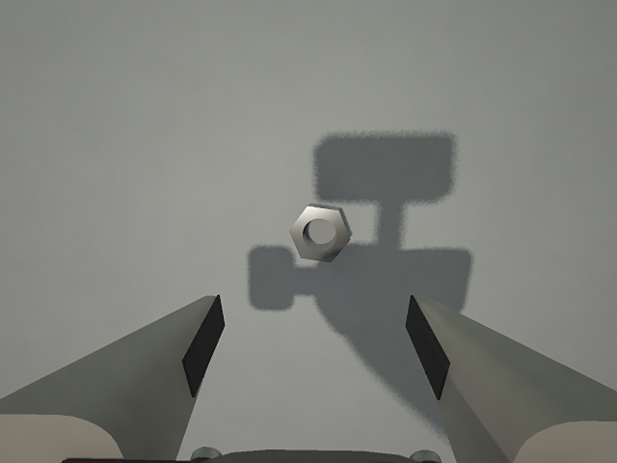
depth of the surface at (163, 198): 179 millimetres
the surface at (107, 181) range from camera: 180 millimetres
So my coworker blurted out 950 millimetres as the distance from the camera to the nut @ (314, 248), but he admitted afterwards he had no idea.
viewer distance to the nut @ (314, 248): 164 millimetres
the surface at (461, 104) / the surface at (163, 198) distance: 193 millimetres
